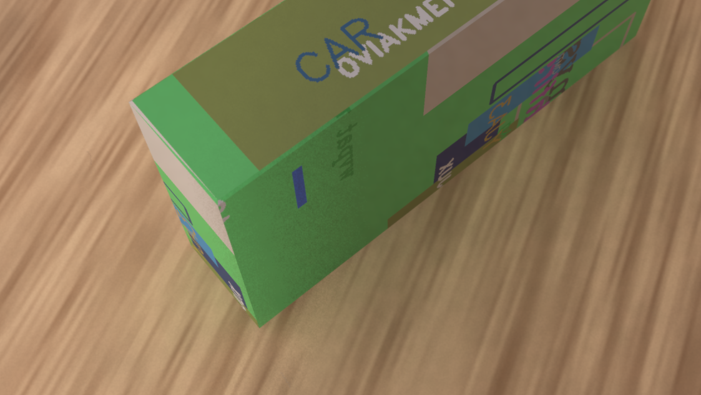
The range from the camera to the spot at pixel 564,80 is 34.8cm.
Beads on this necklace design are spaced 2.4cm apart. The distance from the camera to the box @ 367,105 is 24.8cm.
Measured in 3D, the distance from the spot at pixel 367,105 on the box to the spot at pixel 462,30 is 3.5cm.
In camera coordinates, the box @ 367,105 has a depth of 24.8cm.
